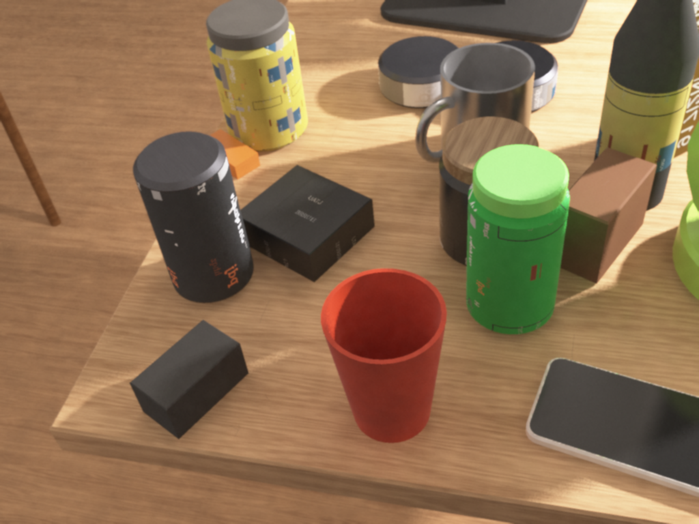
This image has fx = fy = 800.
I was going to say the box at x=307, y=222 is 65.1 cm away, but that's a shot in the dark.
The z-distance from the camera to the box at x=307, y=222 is 63.4 cm.
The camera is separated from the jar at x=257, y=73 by 69.1 cm.
